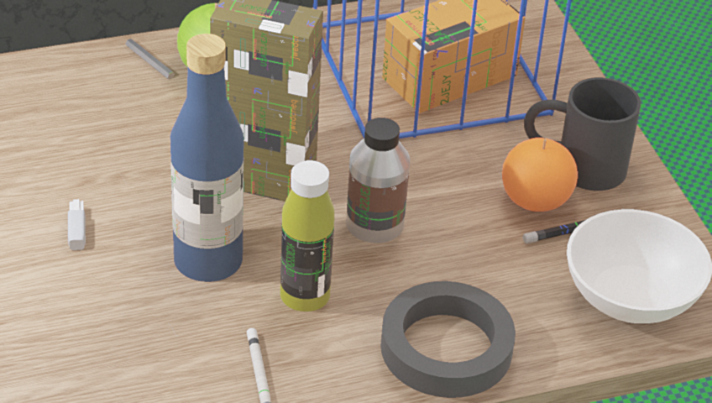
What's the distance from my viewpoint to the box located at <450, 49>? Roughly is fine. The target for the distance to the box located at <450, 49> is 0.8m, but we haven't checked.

1.6m

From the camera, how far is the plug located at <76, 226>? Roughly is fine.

1.5m

